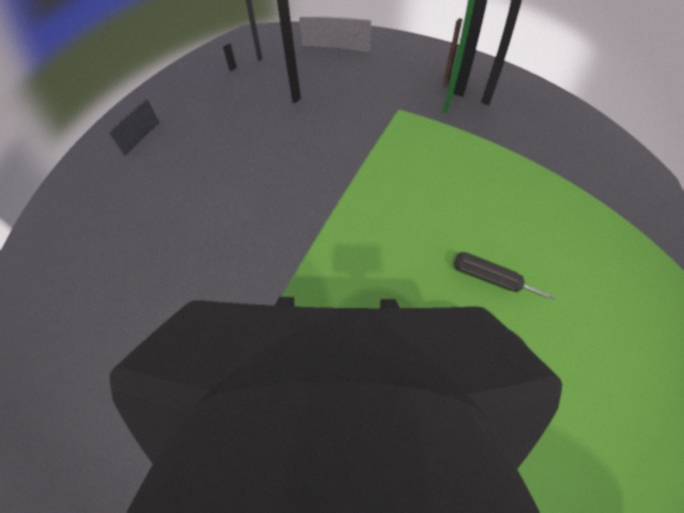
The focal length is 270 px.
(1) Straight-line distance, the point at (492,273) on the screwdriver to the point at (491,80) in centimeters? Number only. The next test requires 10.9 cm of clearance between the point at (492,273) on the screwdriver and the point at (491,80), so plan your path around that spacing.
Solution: 238.3
